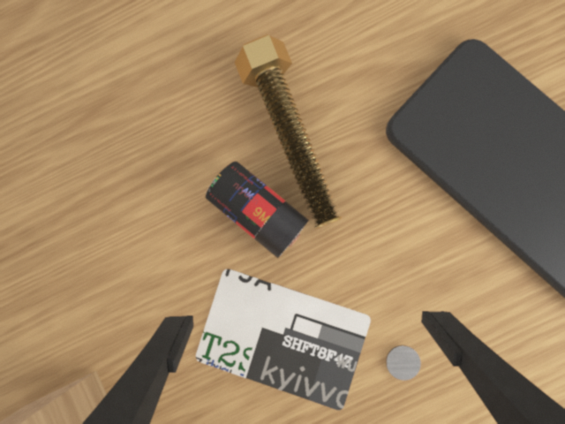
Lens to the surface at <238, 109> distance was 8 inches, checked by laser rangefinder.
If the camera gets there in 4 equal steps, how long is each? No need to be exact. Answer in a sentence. Going by the figure you gave, it's 2 inches.
